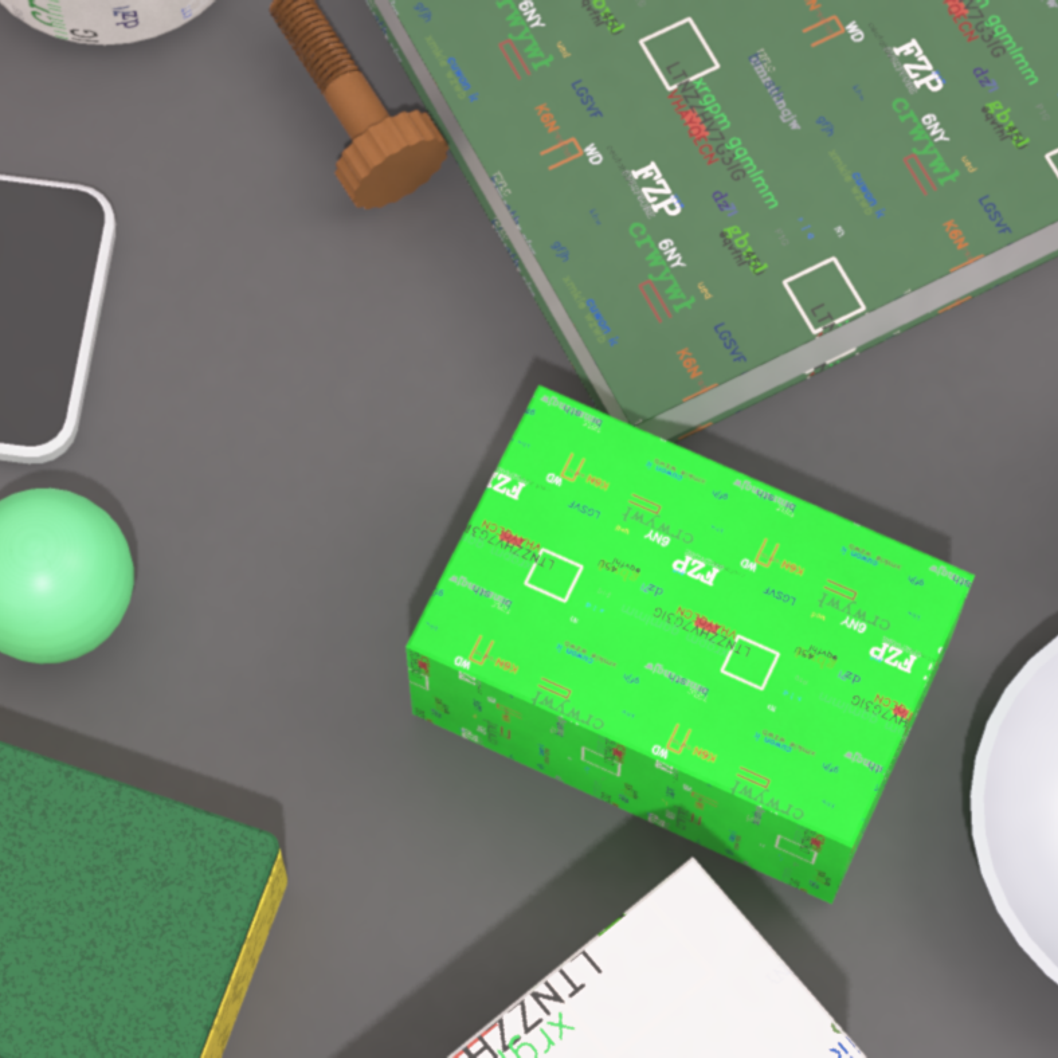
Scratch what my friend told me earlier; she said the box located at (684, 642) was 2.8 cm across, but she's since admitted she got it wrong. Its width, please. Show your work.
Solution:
Distance ≈ 79.9 cm
Edges: (461, 541), (904, 740)
Size in pixels = √((904 − 461)² + (740 − 541)²) = 486 px
Focal length ≈ 3430 px
True size = distance × size in pixels ÷ focal length = 79.9 × 486 ÷ 3430 = 11.3 cm
